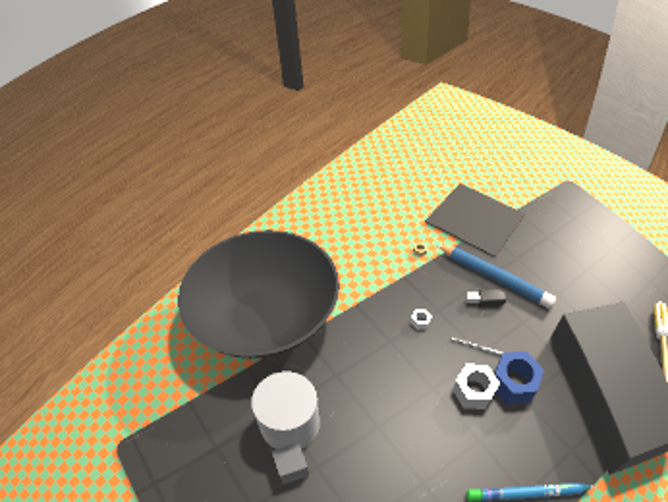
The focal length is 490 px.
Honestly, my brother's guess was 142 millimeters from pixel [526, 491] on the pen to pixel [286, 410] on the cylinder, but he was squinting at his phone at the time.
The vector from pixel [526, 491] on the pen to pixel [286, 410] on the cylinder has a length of 192 millimeters.
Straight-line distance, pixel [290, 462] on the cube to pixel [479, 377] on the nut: 171 millimeters.
